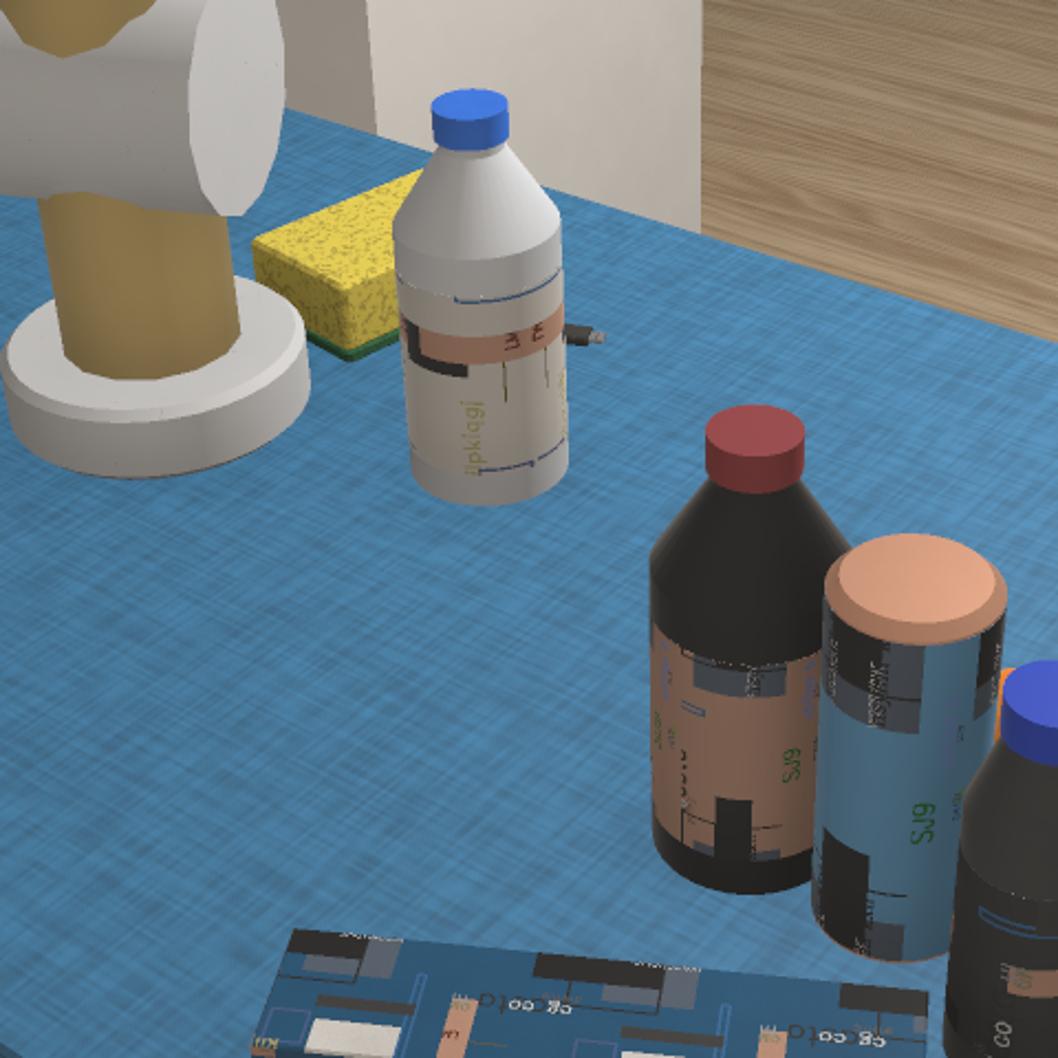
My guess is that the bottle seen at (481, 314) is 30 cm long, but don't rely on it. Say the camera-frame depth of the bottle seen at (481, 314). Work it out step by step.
Actual size: about 17.1 cm
Edge pixels: (471, 88), (487, 505)
Size in pixels = sqrt((487 - 471)^2 + (505 - 88)^2) = 417 px
Focal length: about 2270 px
Depth = focal length * actual size / size in pixels = 2270 * 17.1 / 417 = 93.1 cm
